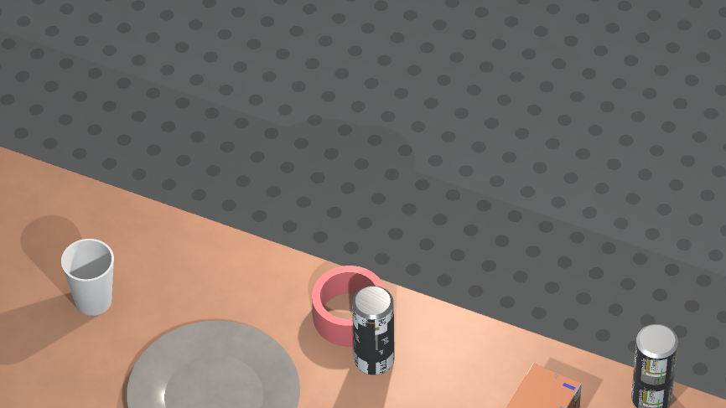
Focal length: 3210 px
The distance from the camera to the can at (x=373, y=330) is 411 cm.
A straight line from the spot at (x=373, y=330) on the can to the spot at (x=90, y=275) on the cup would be 41 cm long.
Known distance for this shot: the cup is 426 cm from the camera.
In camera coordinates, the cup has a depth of 426 cm.
